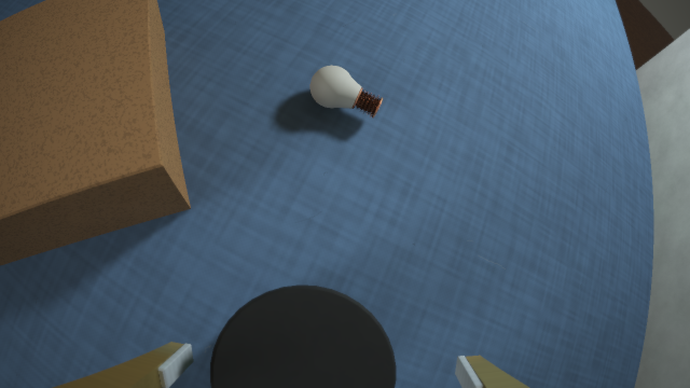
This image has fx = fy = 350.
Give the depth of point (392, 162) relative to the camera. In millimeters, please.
~201 mm
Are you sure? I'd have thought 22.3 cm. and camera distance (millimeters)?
~201 mm
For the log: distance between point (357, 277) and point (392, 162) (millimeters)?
~71 mm
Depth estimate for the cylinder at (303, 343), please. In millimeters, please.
~86 mm
